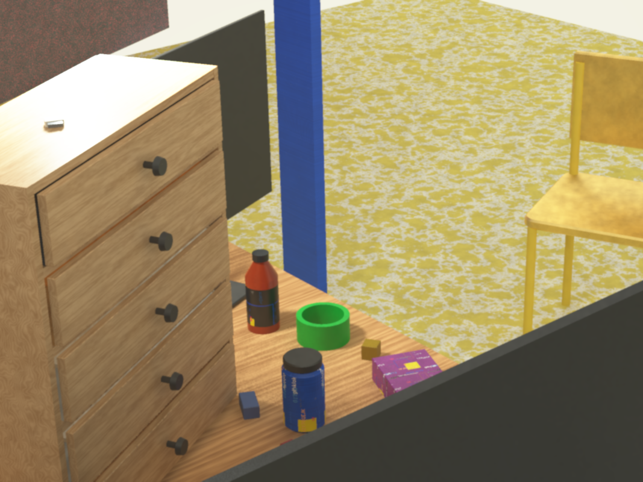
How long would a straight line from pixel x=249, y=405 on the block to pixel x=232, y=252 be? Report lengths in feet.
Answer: 2.1 ft
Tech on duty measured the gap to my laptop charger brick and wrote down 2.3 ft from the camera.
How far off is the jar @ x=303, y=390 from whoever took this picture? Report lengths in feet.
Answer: 6.8 ft
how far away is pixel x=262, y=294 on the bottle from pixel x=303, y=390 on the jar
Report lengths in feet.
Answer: 1.1 ft
